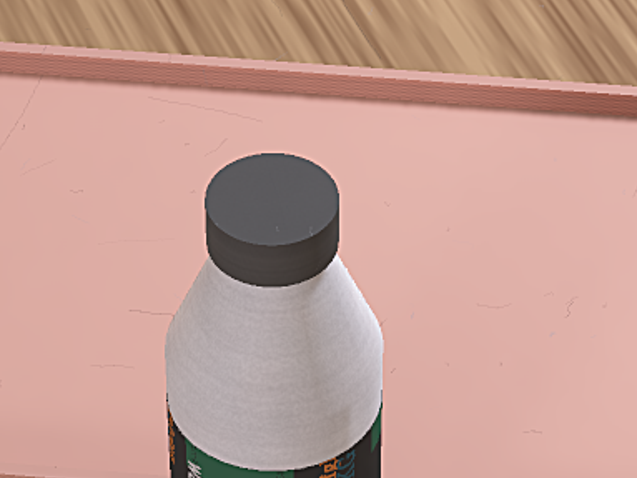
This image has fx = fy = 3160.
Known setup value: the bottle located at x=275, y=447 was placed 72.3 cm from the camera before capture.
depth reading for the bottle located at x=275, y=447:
72.3 cm
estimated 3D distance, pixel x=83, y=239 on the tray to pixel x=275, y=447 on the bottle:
20.3 cm
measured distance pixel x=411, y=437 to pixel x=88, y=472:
8.9 cm
